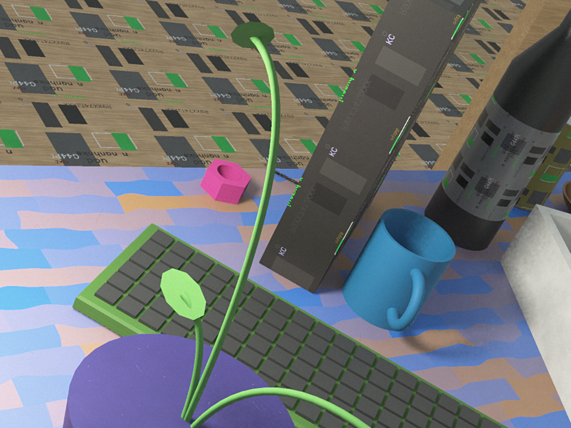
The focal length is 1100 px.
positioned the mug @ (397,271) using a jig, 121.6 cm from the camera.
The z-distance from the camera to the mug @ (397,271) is 121.6 cm.
